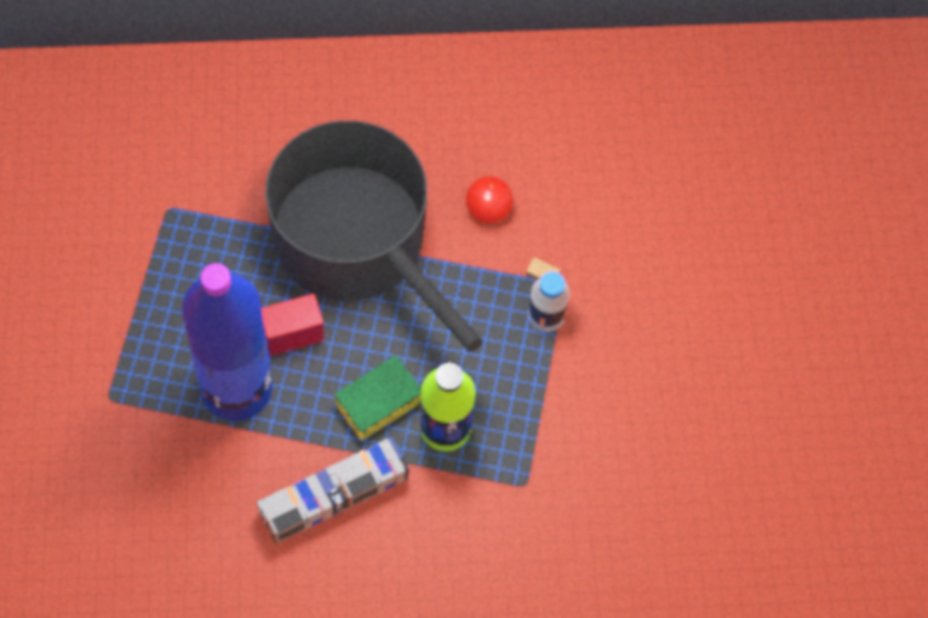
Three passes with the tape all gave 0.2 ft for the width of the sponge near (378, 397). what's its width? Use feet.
0.2 ft
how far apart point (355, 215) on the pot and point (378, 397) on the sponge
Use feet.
0.8 ft
